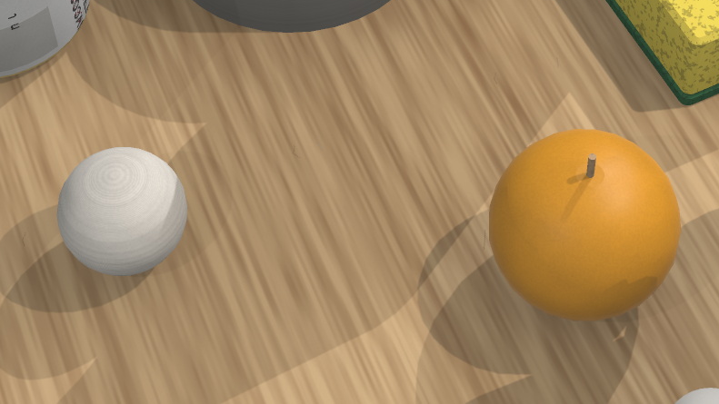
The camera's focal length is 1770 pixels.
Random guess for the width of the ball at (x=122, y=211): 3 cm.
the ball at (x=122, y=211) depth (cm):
58
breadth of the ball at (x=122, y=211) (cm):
4
